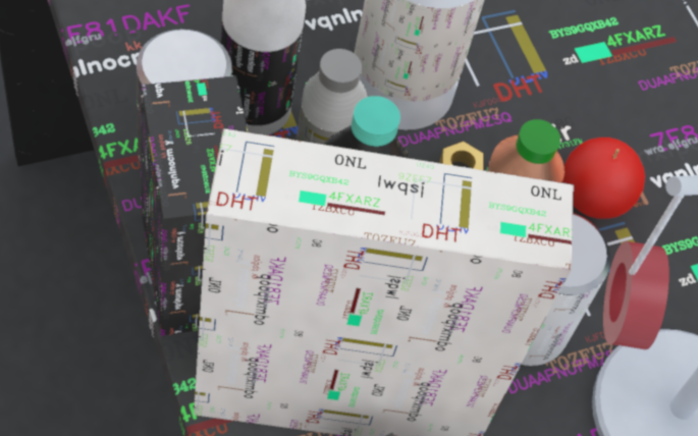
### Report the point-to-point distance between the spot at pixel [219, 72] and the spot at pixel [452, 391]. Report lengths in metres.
0.278 metres

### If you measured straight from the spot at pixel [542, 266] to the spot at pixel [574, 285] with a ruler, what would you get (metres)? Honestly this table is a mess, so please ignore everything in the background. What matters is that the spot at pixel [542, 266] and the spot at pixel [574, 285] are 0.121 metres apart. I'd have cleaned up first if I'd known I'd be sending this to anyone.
0.121 metres

